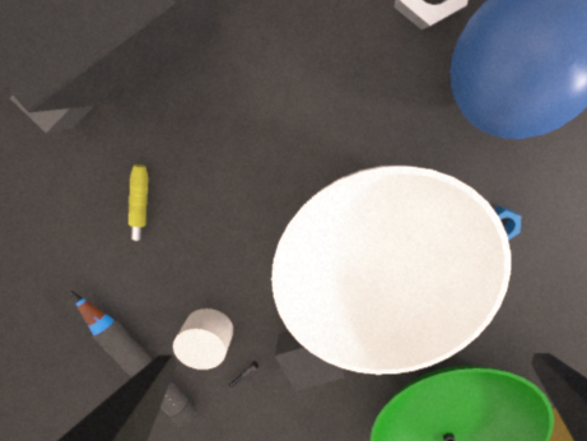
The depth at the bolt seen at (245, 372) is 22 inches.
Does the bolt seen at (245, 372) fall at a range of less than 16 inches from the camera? no
